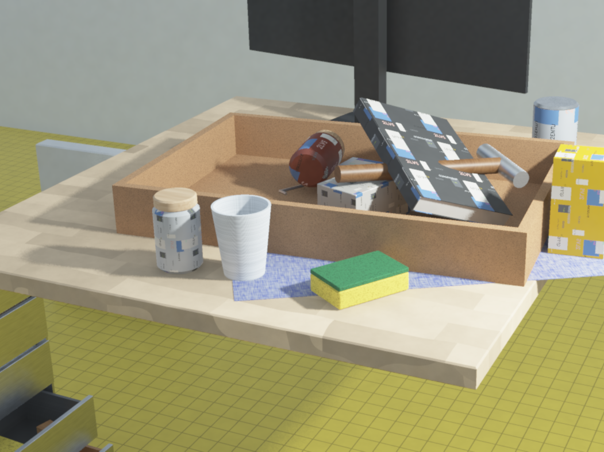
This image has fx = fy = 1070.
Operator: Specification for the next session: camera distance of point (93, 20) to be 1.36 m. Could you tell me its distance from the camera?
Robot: Approximately 5.03 m.
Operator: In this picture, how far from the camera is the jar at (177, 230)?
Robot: Maybe 1.41 m.
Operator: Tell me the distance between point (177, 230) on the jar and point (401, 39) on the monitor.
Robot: Around 0.69 m, point to point.
